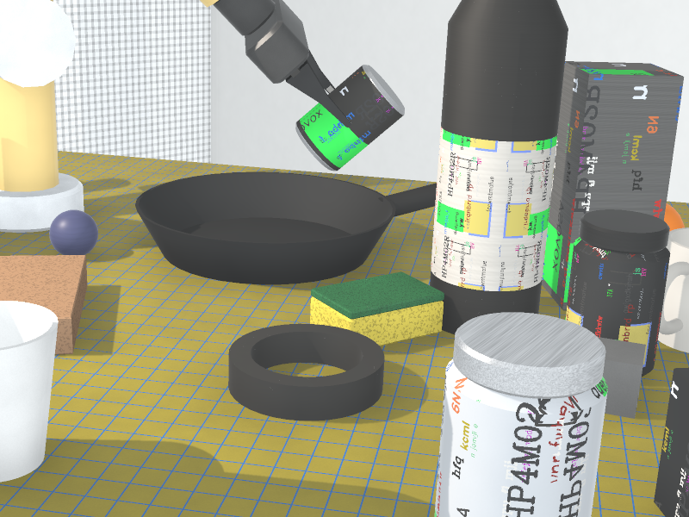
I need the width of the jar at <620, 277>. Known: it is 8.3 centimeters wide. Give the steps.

Actual size = 8.3 cm (given)
No estimate is needed, so the answer is 8.3 cm.
